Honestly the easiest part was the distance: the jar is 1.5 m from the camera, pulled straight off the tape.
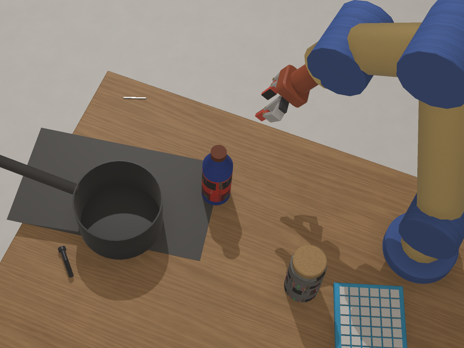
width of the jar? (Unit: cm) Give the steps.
Depth = 150.0 cm (as stated)
Edges: (288, 268), (323, 278)
Size in pixels = sqrt((323 - 288)^2 + (278 - 268)^2) = 36 px
Focal length ≈ 820 px
Real size = depth * size in pixels / focal length = 150.0 * 36 / 820 = 6.6 cm
